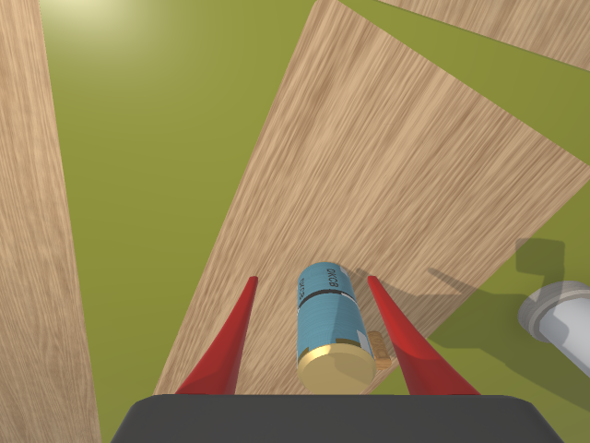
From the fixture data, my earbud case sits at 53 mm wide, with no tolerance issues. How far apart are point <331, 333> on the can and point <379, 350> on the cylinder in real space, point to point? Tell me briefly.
I'd say 162 mm.
